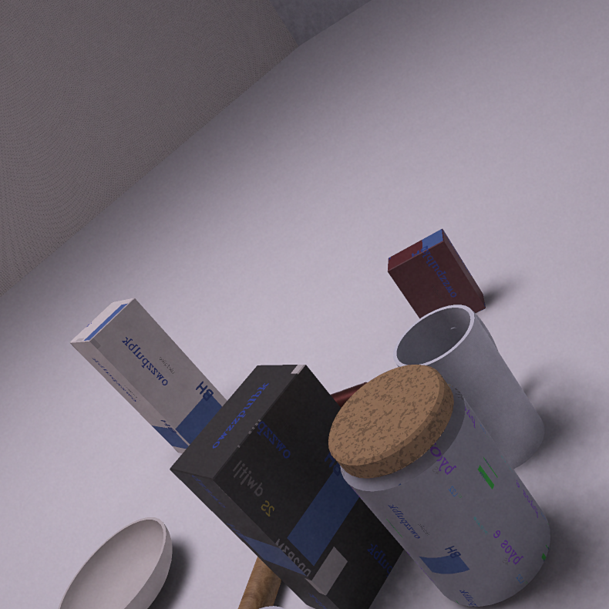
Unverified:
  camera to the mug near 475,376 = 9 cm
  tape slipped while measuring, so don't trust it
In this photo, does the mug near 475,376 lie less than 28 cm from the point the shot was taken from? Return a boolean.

False

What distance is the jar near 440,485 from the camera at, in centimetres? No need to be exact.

It's 36 cm away.

